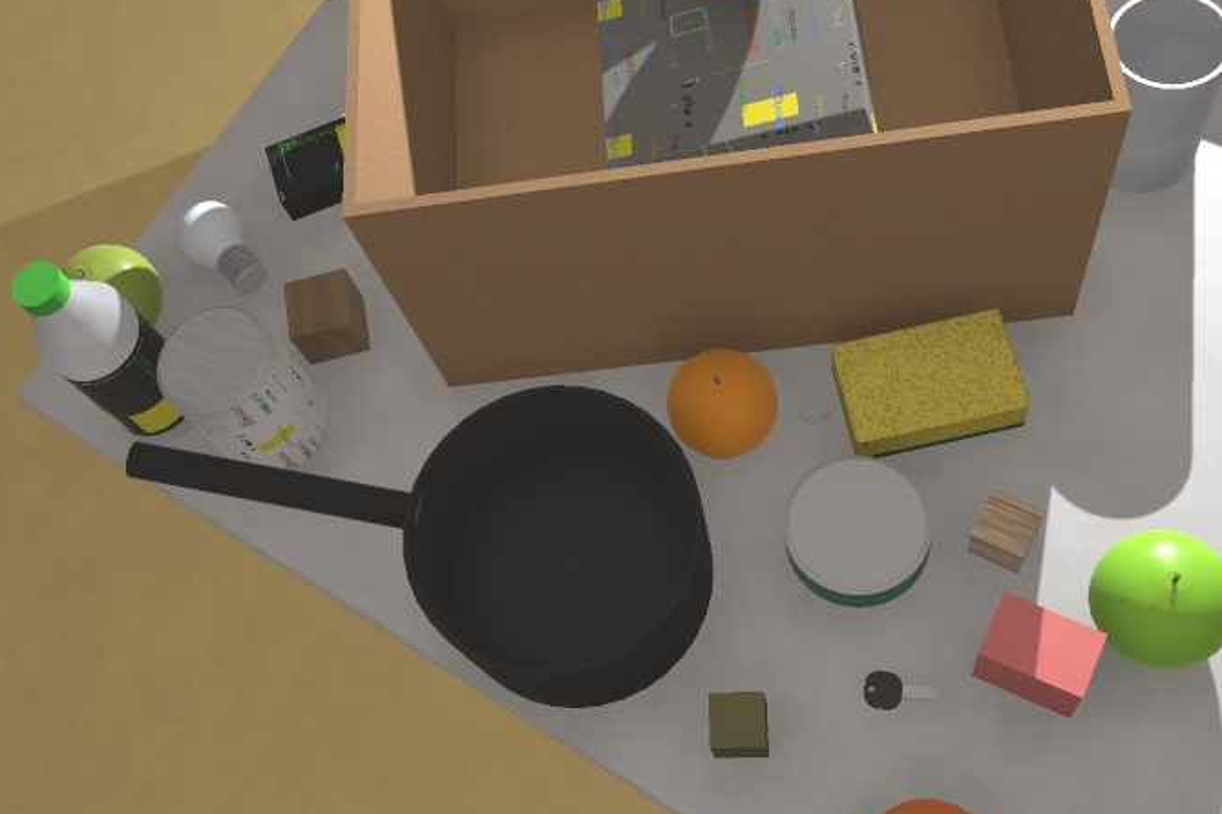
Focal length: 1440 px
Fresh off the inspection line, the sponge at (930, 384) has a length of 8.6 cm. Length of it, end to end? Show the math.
Actual size ≈ 8.6 cm (given)
Answer: 8.6 cm
